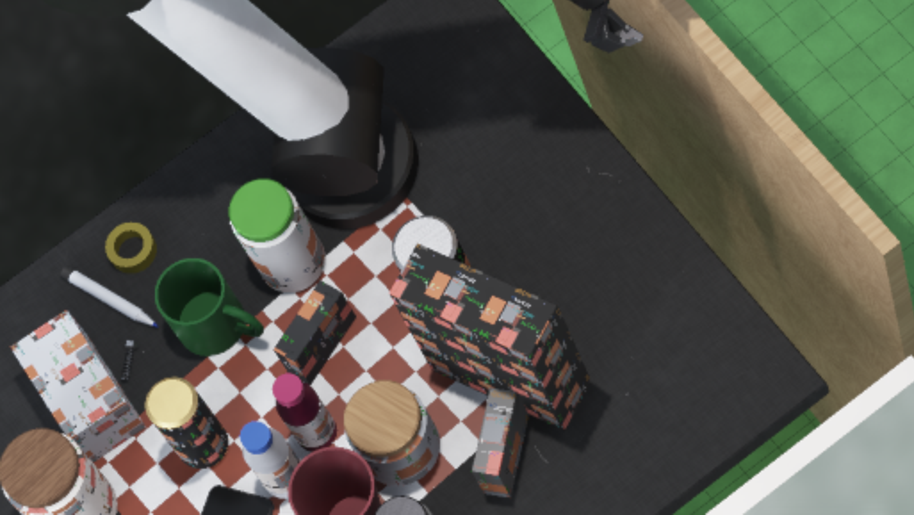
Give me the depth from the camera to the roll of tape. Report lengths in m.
approximately 3.74 metres
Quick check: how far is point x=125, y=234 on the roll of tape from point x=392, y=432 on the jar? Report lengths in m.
approximately 0.41 metres
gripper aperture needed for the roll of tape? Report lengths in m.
approximately 0.05 metres
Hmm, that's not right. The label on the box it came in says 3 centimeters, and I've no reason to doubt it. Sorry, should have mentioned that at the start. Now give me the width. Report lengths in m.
0.03 metres
